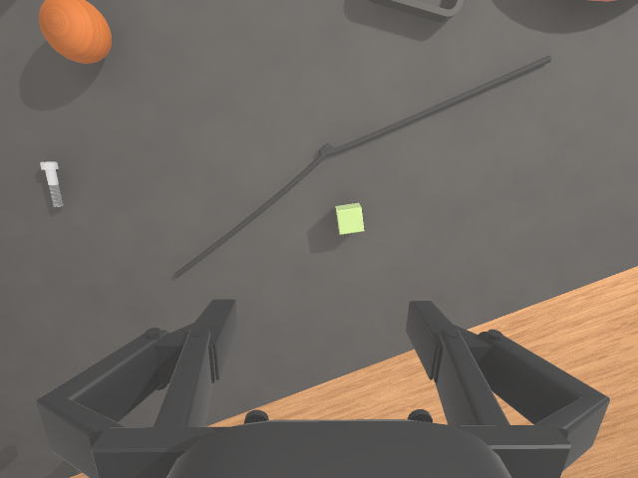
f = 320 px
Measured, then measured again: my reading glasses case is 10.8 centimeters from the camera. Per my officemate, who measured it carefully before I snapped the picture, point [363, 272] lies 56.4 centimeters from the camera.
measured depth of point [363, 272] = 56.4 centimeters
